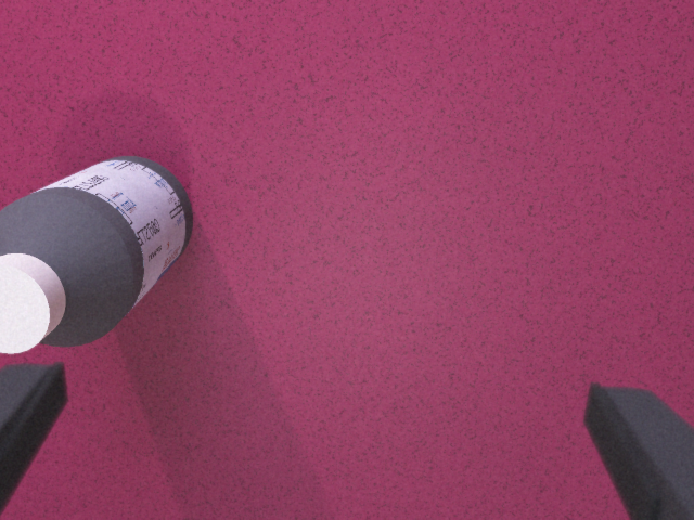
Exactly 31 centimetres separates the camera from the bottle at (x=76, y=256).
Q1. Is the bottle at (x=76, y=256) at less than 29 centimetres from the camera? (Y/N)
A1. N

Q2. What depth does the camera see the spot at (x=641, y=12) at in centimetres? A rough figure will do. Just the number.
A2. 40

